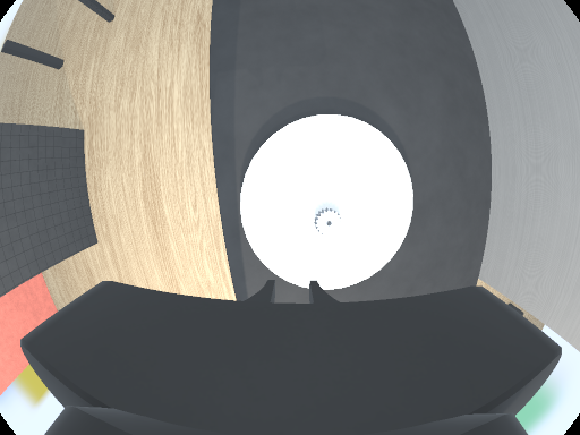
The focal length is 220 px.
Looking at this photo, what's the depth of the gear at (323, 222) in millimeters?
308
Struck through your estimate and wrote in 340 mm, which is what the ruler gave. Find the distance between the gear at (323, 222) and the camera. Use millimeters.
340
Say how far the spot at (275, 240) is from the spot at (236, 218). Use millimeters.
76
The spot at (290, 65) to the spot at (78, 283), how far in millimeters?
2101
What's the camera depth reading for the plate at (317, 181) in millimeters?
344
